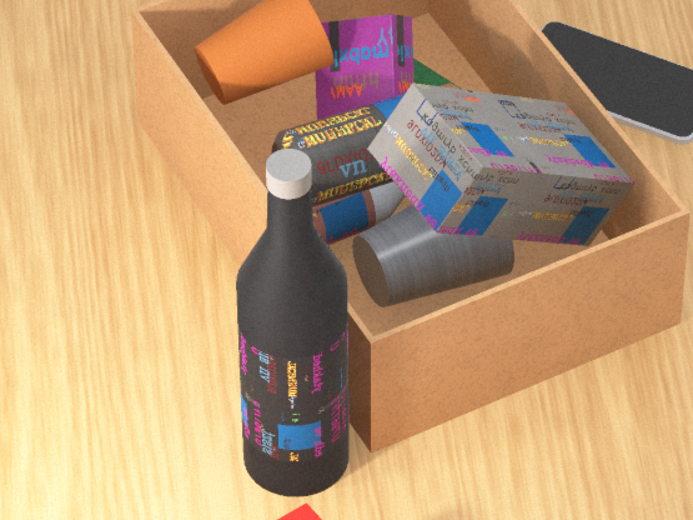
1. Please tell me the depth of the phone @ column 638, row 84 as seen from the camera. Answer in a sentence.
Its depth is about 9.8 ft.
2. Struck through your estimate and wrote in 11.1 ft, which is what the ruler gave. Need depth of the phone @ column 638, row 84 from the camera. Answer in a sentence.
It's 11.1 ft.
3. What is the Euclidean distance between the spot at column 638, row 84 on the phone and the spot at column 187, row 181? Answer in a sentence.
I get 1.4 ft.
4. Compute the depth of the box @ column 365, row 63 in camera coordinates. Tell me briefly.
10.7 ft.
